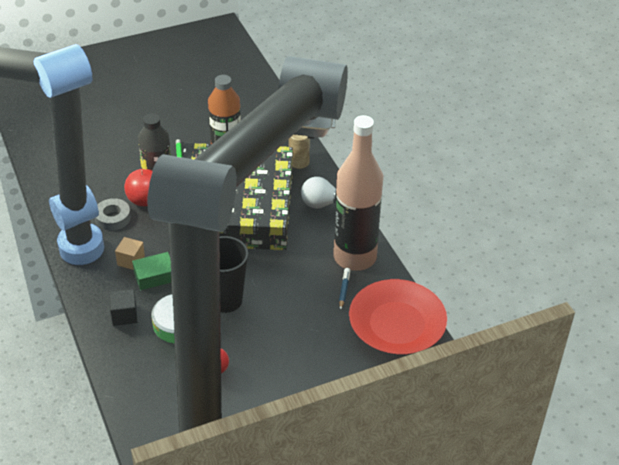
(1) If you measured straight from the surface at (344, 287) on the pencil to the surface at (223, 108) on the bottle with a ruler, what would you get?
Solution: 0.43 meters
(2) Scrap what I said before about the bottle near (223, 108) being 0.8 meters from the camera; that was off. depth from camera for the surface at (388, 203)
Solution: 3.2 meters
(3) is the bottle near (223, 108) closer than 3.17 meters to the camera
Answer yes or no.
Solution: yes
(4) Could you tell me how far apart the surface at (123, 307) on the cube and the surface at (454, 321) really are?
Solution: 1.31 meters
